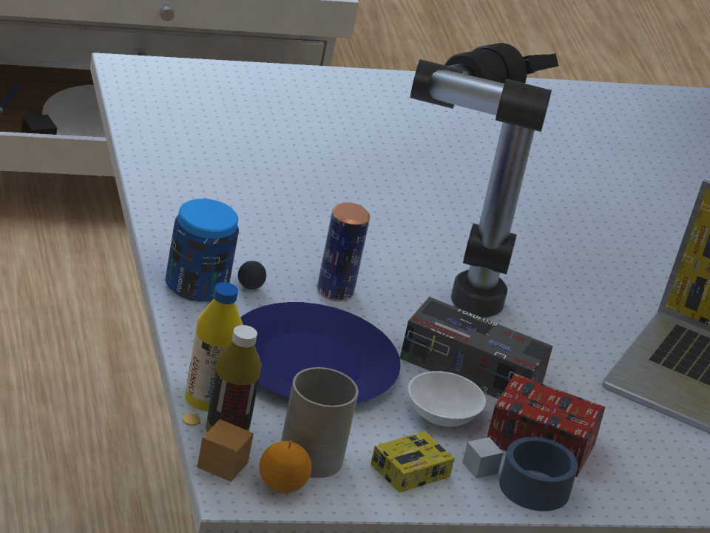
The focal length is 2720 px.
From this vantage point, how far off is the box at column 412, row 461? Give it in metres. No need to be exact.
approx. 3.4 m

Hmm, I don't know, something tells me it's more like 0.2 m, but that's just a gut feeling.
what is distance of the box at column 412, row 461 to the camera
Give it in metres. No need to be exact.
approx. 3.4 m

